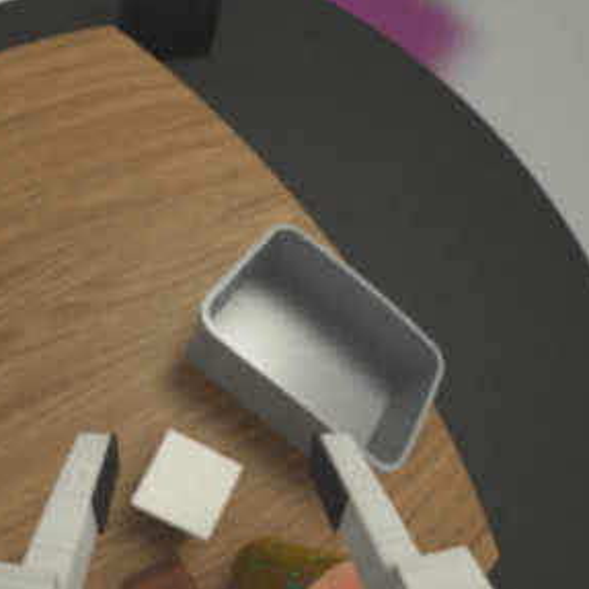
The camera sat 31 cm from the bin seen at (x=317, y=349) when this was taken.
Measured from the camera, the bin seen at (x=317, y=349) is 31 cm away.
